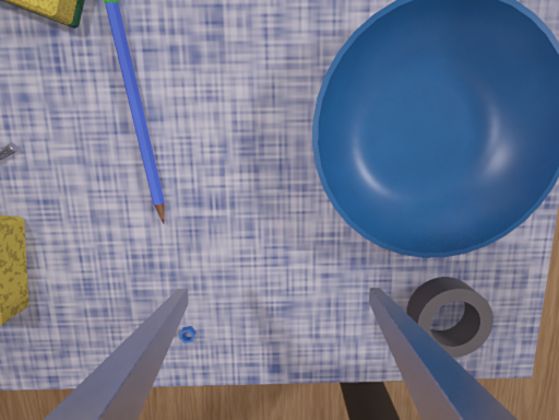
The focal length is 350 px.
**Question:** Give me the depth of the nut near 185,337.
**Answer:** About 24.2 centimetres.

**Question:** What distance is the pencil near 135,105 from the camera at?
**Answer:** About 20.5 centimetres.

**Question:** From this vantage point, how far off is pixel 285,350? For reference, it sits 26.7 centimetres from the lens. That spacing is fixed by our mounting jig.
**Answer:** 26.7 centimetres.

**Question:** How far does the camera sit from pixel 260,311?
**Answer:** About 26 centimetres.

